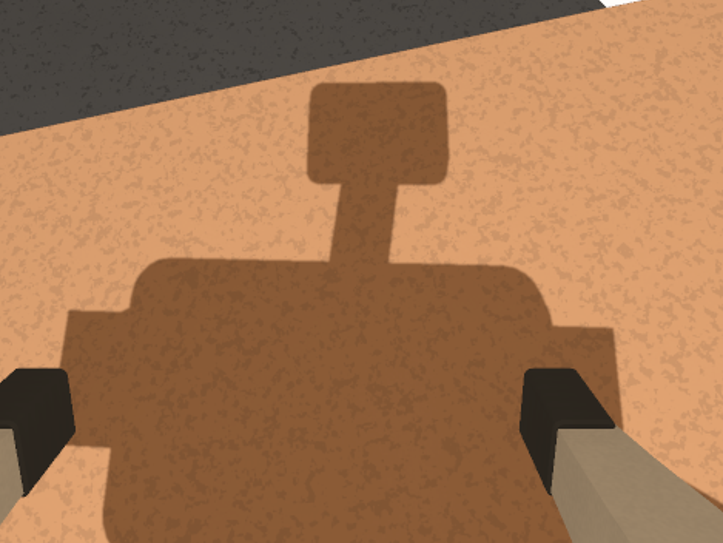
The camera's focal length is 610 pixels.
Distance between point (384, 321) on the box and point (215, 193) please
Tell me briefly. Close to 6.1 centimetres.
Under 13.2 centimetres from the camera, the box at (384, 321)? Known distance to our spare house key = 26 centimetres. No.
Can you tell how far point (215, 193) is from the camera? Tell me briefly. Maybe 17.3 centimetres.
